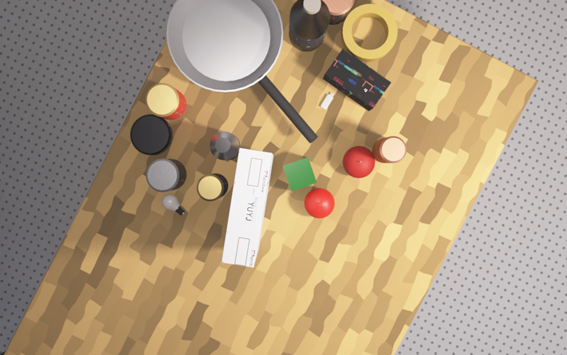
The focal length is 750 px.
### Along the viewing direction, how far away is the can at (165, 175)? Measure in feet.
4.8 feet

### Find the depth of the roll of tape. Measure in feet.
5.1 feet

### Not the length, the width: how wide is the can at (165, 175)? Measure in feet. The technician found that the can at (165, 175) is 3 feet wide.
It looks closer to 0.2 feet, so I'd double-check that 3 feet.

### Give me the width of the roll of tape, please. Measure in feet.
0.4 feet

